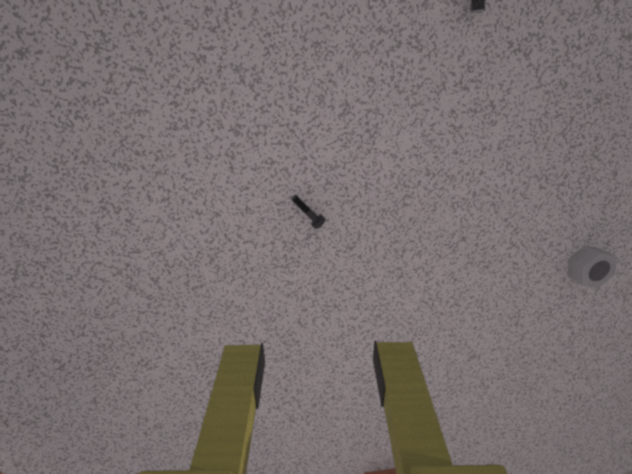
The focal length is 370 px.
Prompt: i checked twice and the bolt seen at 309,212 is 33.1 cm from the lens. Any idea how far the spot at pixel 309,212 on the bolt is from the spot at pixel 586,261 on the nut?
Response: 30.4 cm

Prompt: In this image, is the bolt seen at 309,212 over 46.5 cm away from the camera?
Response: no

